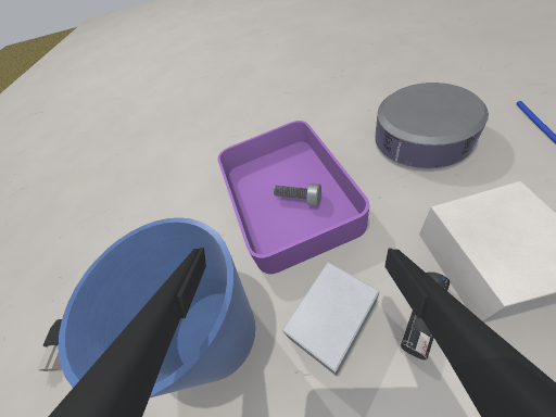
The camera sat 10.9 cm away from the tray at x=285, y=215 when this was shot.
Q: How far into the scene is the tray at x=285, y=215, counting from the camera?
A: From what you told me, 10.9 cm.
